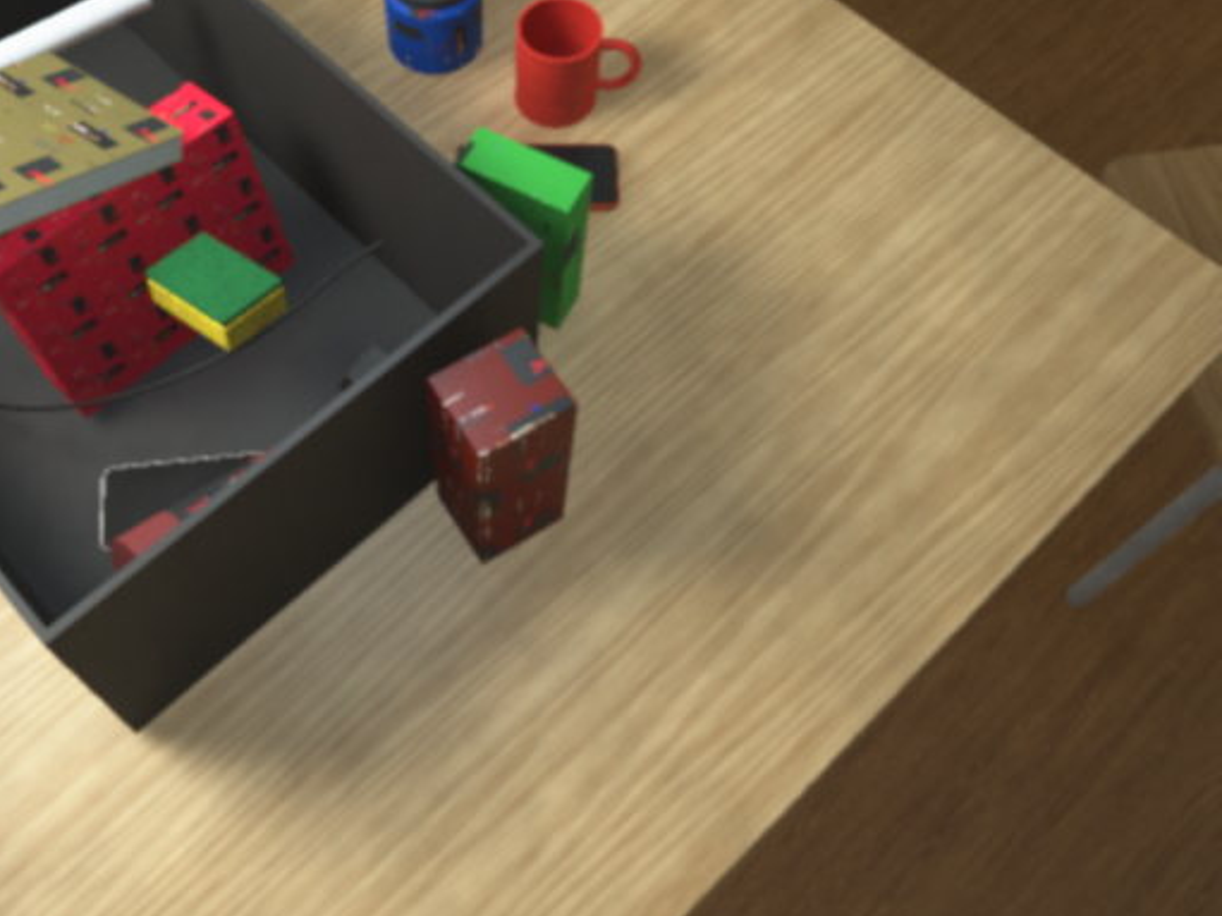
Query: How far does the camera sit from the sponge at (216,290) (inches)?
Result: approx. 35.6 inches
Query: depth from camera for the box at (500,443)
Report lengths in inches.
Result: approx. 32.4 inches
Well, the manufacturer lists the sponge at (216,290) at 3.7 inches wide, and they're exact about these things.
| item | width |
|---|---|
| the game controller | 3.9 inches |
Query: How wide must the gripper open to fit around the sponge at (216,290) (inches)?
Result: 3.7 inches
